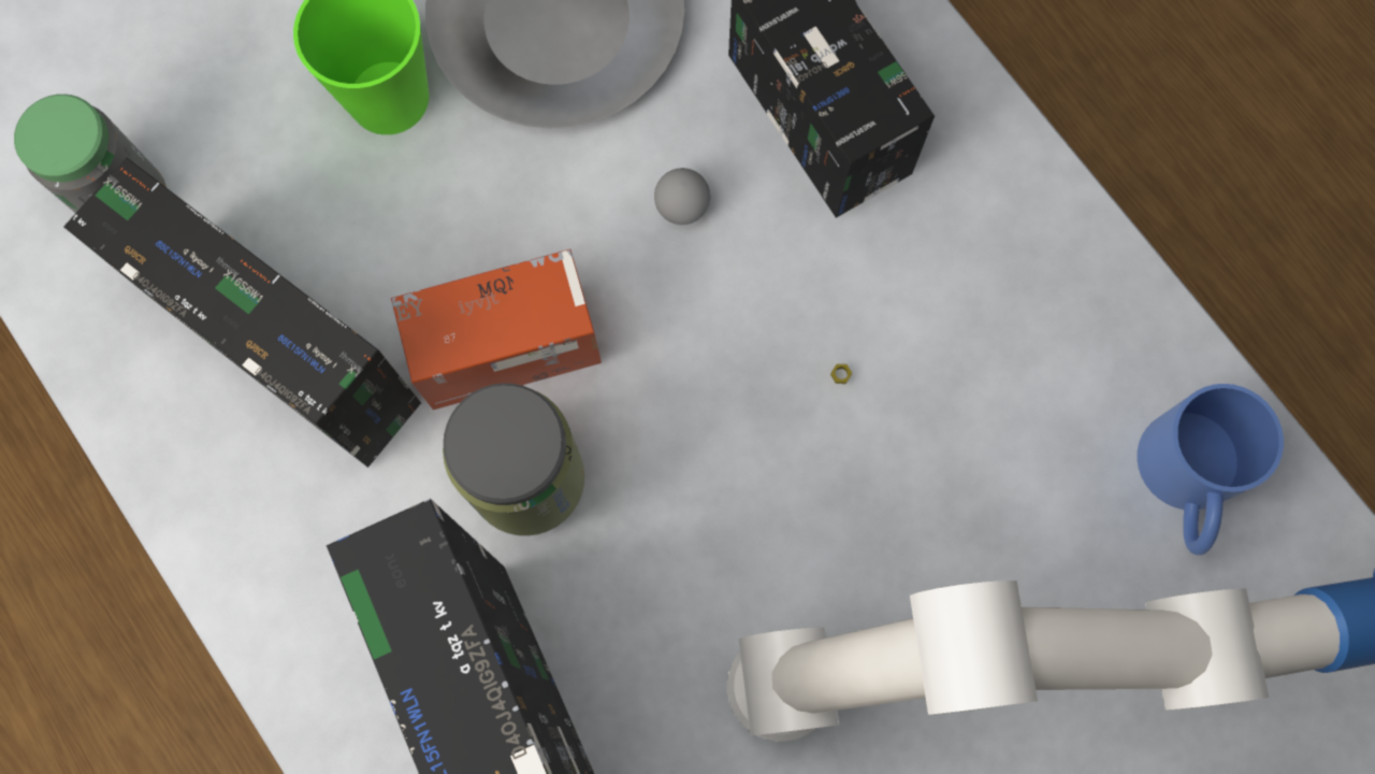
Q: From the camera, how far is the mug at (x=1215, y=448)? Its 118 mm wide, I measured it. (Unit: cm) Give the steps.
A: Real span ≈ 11.8 cm (your figure)
Edges: (1165, 503), (1256, 394)
Span in the image = √((1256 - 1165)² + (503 - 394)²) = 142 px
Focal length ≈ 1450 px
Depth = focal length · real span / span in the image = 1450 · 11.8 / 142 = 120.5 cm
